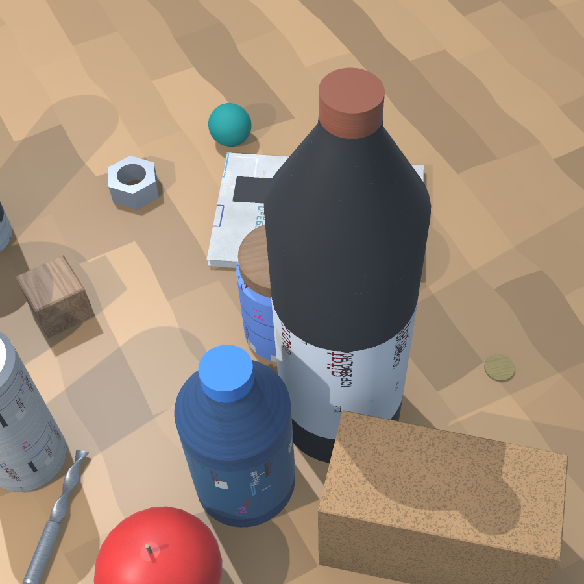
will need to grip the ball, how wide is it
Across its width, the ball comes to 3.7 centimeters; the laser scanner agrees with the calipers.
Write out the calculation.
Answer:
Actual size = 3.7 cm (your figure)
No estimate is needed, so the answer is 3.7 cm.
